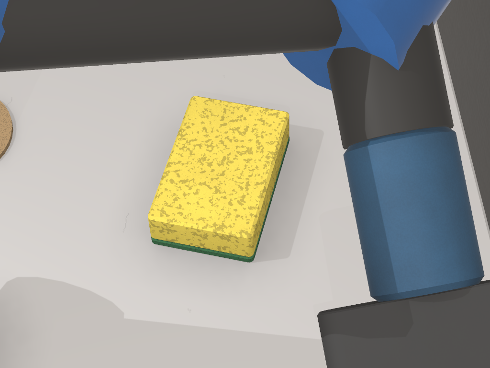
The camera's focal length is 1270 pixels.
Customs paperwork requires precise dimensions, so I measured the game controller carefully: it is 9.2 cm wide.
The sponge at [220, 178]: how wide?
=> 7.7 cm.
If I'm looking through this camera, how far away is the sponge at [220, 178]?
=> 87.5 cm.
